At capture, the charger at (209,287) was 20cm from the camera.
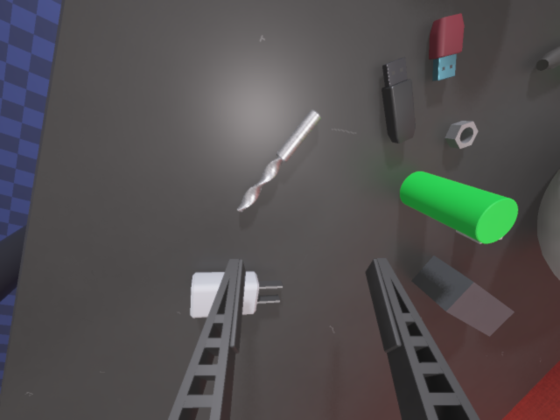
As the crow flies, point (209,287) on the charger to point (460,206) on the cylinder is 20.2cm.
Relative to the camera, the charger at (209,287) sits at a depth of 20cm.
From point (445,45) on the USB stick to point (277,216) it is 18.1cm.
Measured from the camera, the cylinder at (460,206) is 17.9cm away.
